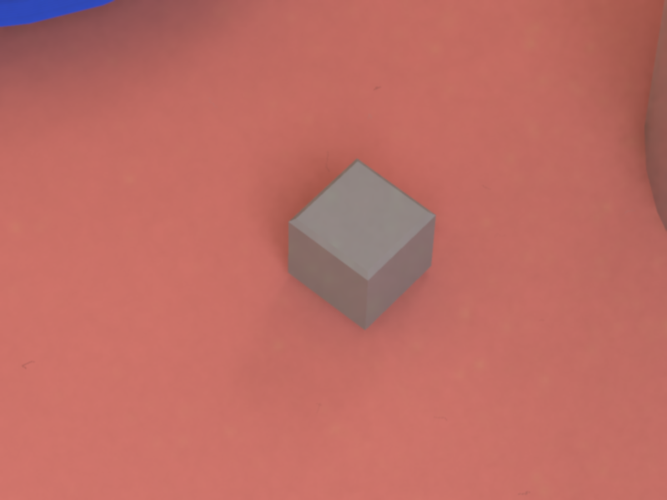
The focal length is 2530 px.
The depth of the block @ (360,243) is 65.3 cm.
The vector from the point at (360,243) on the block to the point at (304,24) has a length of 9.9 cm.
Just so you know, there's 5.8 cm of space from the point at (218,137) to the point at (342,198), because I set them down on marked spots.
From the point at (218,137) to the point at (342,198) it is 5.8 cm.
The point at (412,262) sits 66.3 cm from the camera.
